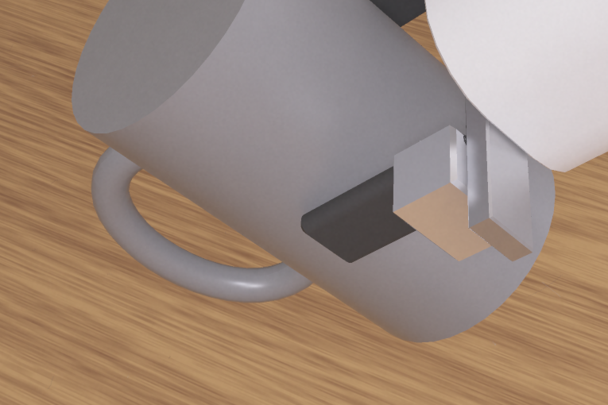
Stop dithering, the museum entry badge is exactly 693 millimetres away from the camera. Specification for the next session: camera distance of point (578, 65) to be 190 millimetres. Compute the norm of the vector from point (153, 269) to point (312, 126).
Somewhere around 90 millimetres.

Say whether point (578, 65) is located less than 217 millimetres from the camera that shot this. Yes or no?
no

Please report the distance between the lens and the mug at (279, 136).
Maybe 291 millimetres.

